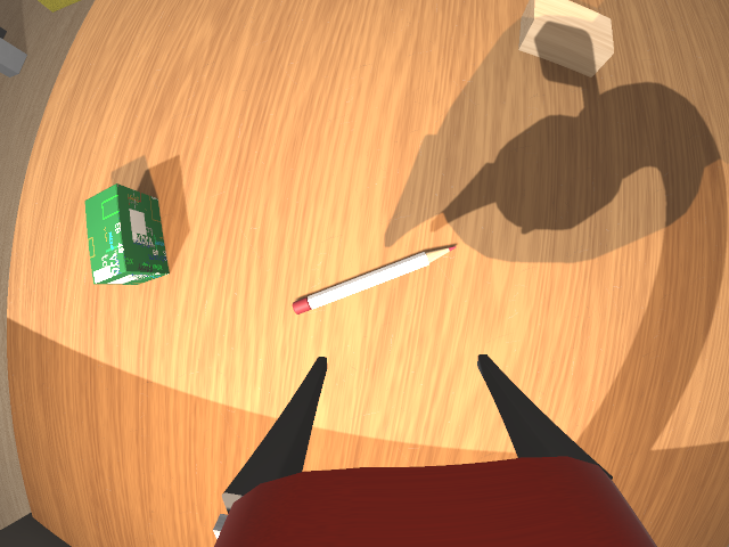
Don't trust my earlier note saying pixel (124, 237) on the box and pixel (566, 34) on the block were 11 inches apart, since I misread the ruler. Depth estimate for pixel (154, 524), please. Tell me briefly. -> It's 11.2 inches away.
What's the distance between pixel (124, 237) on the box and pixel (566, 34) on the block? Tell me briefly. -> Around 15.6 inches.
